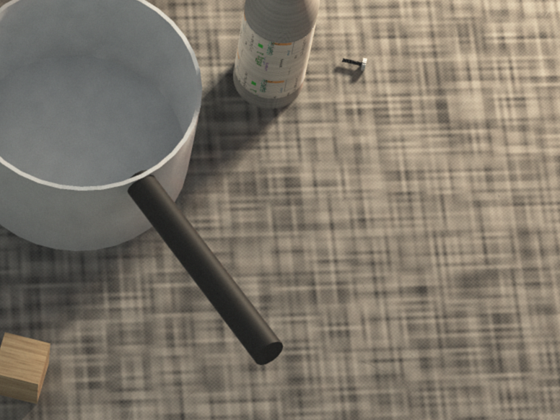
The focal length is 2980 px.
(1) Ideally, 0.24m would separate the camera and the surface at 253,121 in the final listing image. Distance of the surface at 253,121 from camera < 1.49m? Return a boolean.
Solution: False
